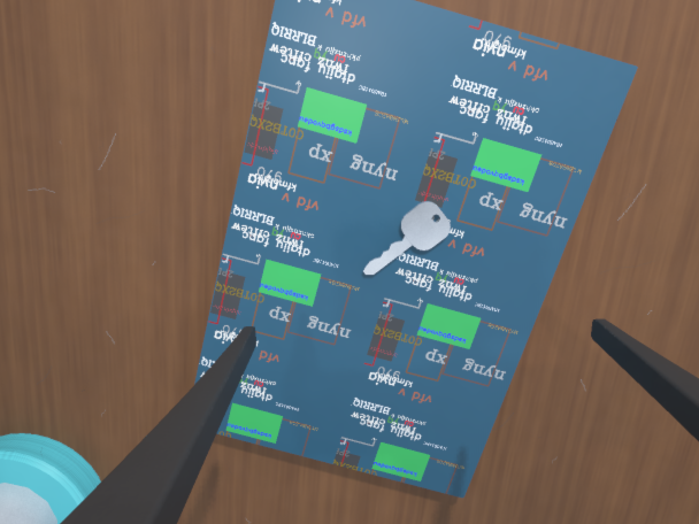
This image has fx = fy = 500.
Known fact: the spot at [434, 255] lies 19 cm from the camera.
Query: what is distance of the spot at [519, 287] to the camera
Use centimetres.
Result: 19.2cm from the camera.
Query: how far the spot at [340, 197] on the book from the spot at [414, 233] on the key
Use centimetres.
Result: It comes to 3.1cm.
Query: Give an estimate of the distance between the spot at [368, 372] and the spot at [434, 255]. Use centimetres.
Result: 5.6cm
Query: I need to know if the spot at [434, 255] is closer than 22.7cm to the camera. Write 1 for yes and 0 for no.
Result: 1
